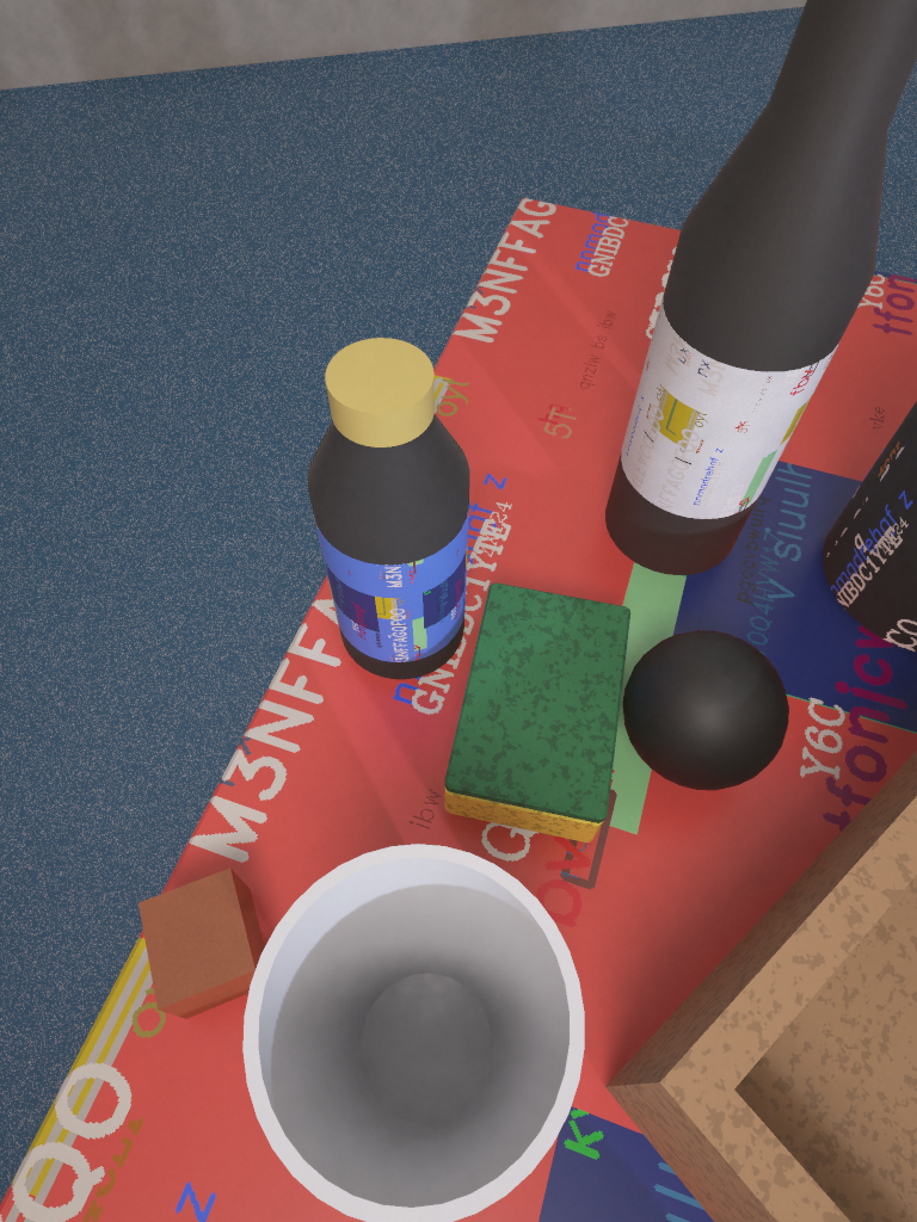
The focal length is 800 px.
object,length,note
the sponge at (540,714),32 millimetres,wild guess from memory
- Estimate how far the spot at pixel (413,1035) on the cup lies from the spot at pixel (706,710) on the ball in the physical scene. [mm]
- From the spot at pixel (706,710) on the ball to the spot at pixel (413,1035) on the cup it is 139 millimetres.
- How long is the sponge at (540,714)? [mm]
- The span of the sponge at (540,714) along its longest direction is 88 millimetres.
